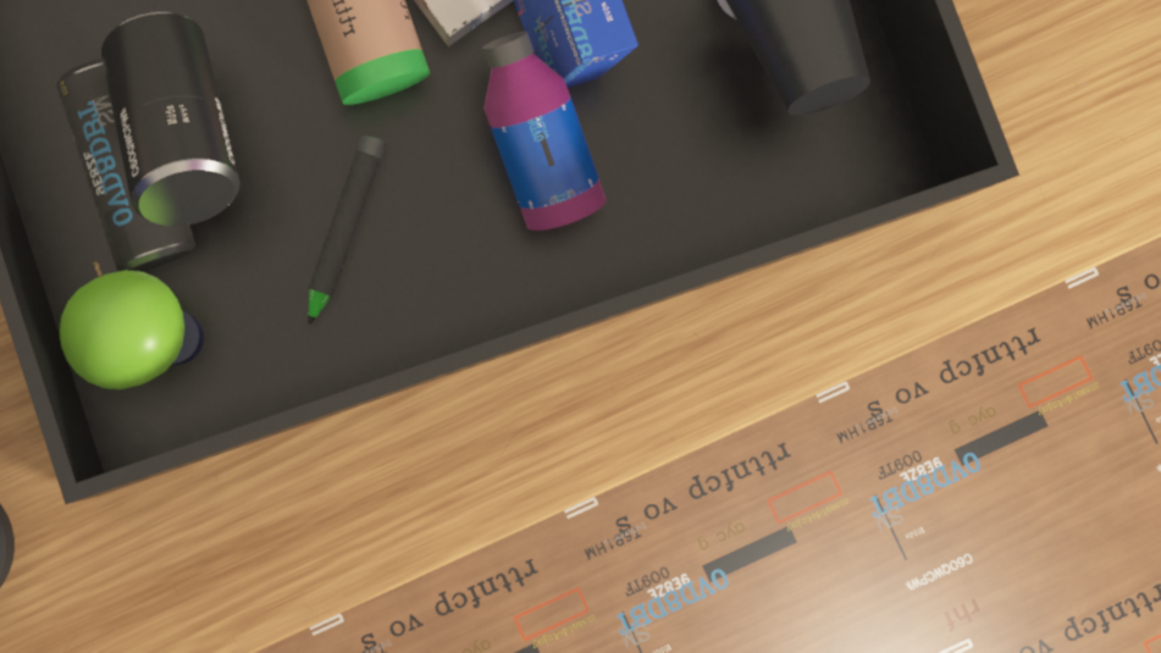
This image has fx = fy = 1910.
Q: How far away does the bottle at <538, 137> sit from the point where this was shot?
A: 119.1cm
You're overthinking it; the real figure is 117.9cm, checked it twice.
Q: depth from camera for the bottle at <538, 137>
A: 117.9cm
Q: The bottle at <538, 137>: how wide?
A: 5.2cm
